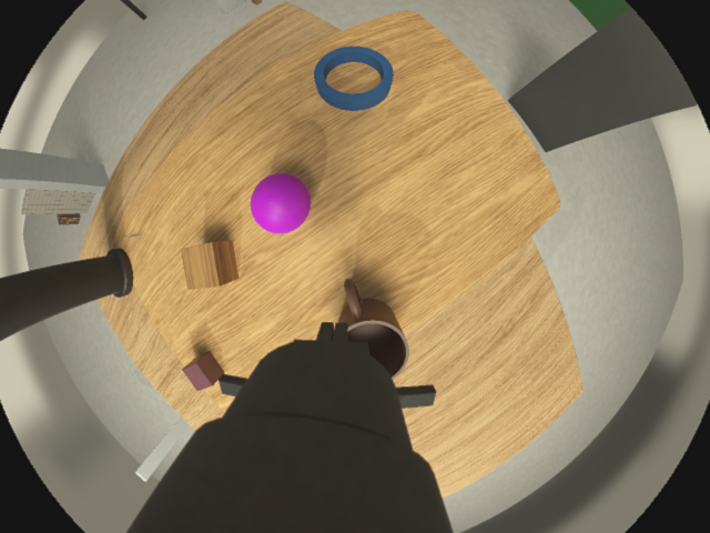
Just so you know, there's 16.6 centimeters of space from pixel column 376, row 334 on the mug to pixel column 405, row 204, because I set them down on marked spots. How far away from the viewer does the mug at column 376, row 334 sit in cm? 29.2 centimeters.
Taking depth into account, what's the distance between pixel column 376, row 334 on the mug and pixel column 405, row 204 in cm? 16.6 centimeters.
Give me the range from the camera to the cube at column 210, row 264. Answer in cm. 23.3 centimeters.
